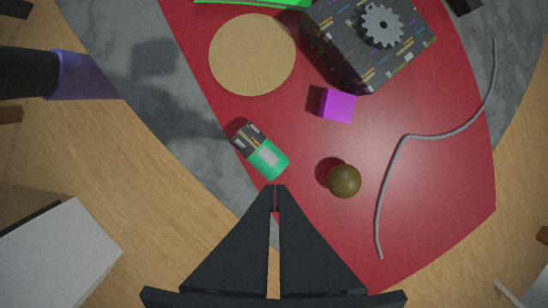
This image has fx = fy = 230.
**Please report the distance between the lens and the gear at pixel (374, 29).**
roughly 6.4 inches

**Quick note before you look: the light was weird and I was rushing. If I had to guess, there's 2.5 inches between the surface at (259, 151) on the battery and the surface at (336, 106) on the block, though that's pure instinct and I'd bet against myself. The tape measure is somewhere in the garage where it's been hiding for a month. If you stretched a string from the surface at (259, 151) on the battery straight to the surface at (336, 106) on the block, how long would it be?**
roughly 3.6 inches

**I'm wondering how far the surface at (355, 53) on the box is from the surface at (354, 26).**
roughly 1.1 inches

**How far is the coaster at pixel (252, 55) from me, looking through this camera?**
roughly 9.3 inches

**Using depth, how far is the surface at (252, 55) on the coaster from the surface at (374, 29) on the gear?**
roughly 5.3 inches

